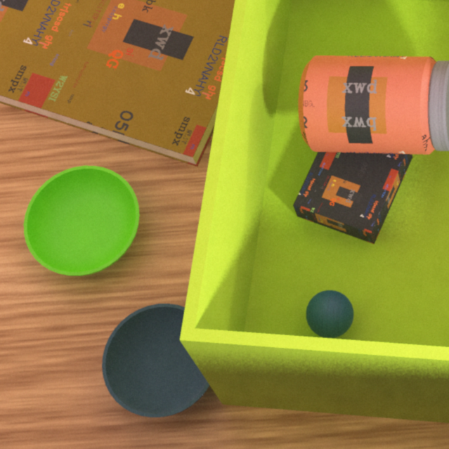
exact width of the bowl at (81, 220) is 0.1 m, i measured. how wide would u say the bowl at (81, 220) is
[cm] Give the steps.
Physical span ≈ 10.0 cm (your figure)
So the width is 10.0 cm.
